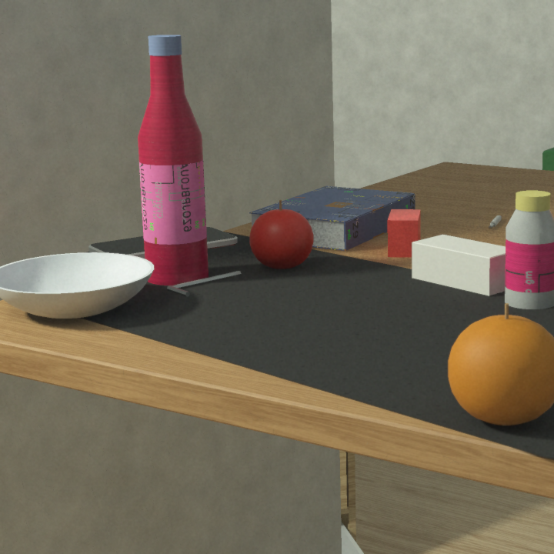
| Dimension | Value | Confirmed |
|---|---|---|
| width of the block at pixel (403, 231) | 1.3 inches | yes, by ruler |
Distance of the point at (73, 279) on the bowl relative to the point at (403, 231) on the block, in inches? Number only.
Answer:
13.2
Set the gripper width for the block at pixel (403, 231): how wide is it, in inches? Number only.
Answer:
1.3
